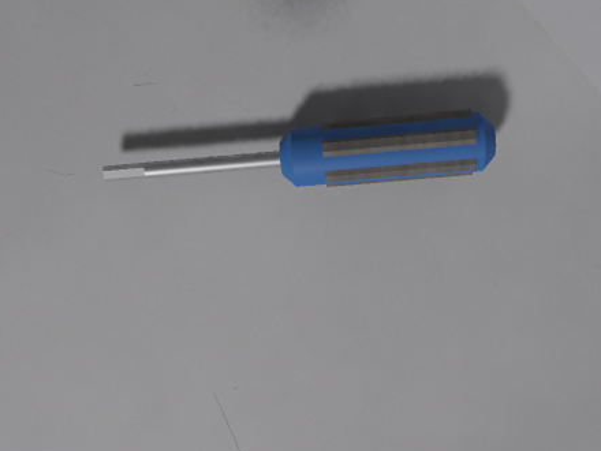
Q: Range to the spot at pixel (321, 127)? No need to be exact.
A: Looks like 17 centimetres.
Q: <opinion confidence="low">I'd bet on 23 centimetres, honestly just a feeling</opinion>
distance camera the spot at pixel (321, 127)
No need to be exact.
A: Its depth is about 17 centimetres.
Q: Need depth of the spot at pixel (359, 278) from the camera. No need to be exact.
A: 19 centimetres.
